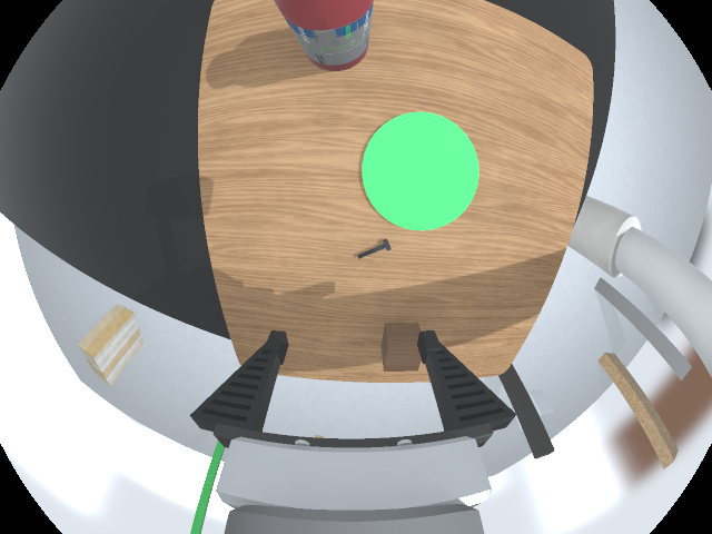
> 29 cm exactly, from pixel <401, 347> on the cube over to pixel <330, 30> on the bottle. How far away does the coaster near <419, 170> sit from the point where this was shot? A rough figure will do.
21 cm
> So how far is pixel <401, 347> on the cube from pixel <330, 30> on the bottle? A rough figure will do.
29 cm
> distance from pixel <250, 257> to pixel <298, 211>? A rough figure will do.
8 cm
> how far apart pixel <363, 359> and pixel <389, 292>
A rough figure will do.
12 cm
